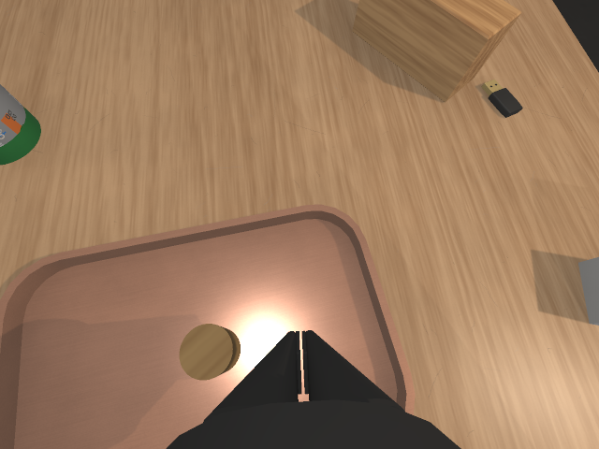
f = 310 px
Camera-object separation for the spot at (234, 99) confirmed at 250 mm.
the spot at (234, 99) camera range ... 250 mm
